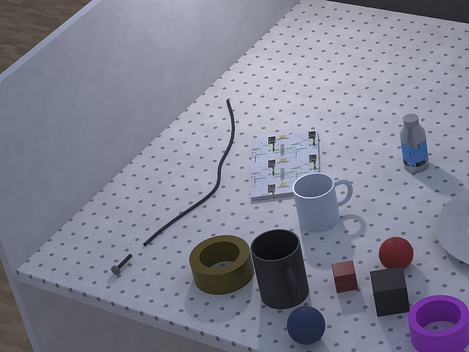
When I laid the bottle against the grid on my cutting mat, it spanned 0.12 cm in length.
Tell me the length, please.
I think there's been a mix-up: it looks like 0.12 metres, not 0.12 cm.
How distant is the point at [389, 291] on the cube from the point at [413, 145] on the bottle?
0.41 metres.
